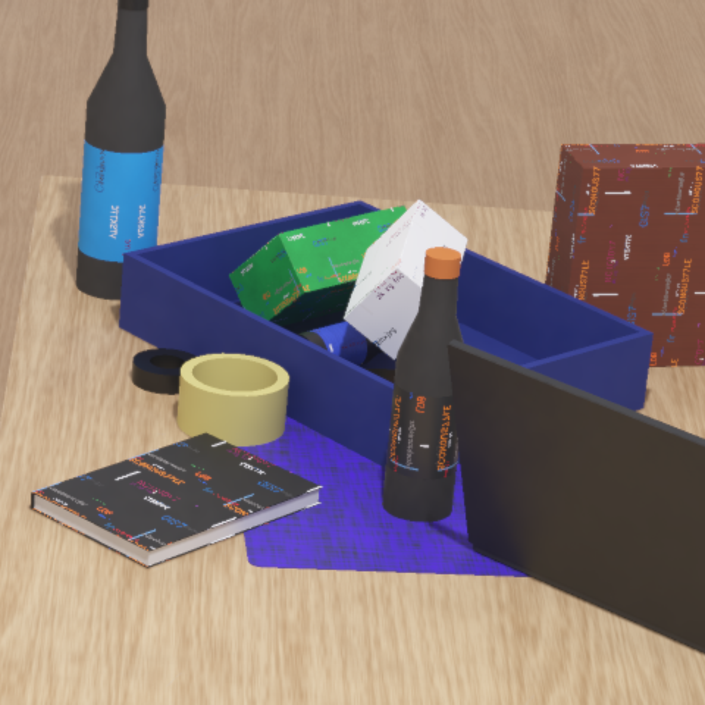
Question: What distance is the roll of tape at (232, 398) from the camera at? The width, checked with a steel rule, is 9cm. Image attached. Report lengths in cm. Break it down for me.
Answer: True span = 9.0 cm (given)
Opposite edges: (180, 395), (285, 404)
Apparent span = √((285 - 180)² + (404 - 395)²) = 105 px
Focal length ≈ 3380 px
Depth = focal length · true span / apparent span = 3380 · 9.0 / 105 = 289.7 cm
